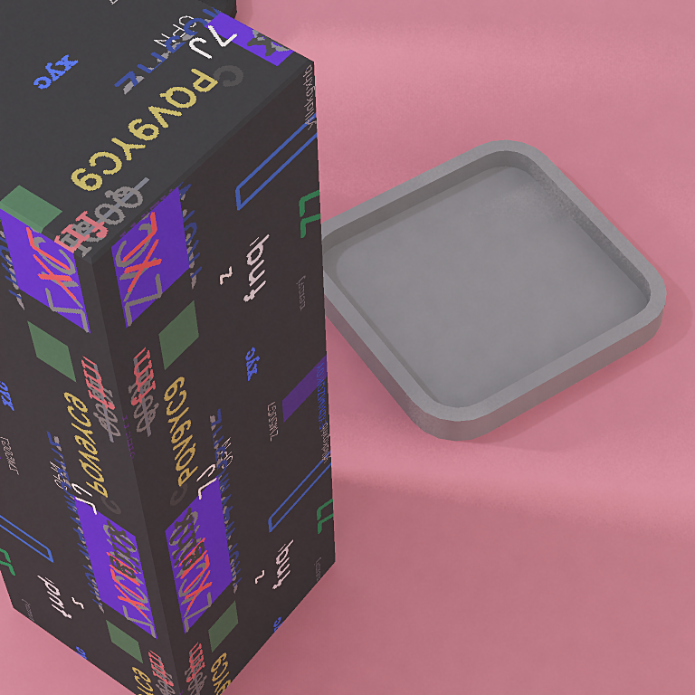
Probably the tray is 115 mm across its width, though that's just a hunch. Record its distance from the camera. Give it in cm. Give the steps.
True span ≈ 9.9 cm
Edges: (358, 354), (603, 215)
Apparent span = √((603 − 358)² + (354 − 215)²) = 282 px
Focal length ≈ 1780 px
Distance from the camera = focal length × true span / apparent span = 1780 × 9.9 / 282 = 62.5 cm
